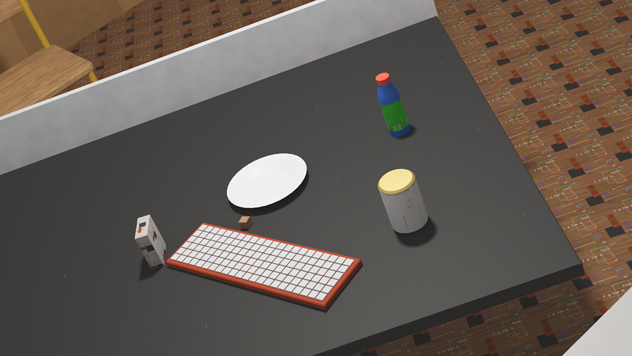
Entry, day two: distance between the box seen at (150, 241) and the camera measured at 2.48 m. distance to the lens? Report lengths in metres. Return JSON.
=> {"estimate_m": 2.48}
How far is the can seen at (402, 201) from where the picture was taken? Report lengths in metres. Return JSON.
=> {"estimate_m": 2.25}
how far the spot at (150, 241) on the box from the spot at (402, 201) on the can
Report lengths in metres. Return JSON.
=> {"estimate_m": 0.67}
